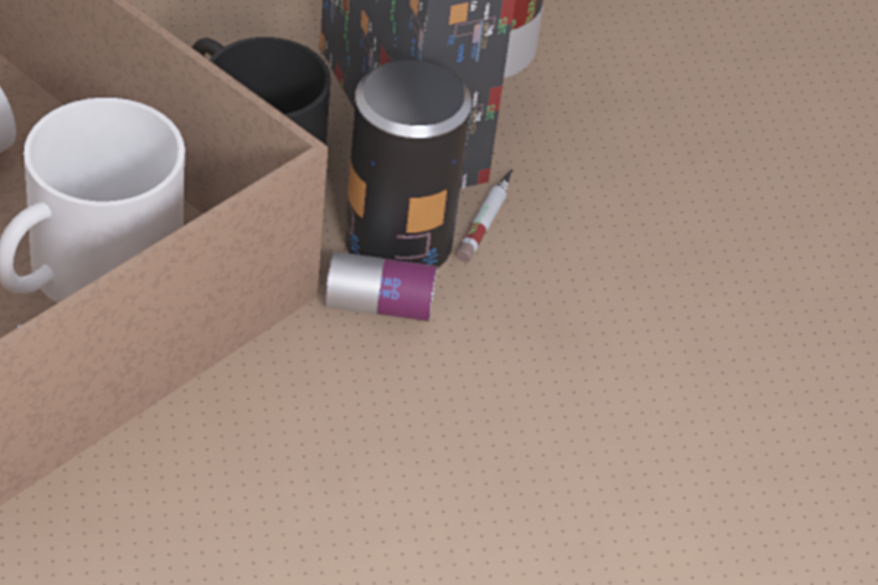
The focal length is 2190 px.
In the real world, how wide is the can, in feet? About 0.2 feet
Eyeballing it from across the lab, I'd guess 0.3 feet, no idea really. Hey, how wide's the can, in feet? About 0.2 feet
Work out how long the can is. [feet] About 0.4 feet
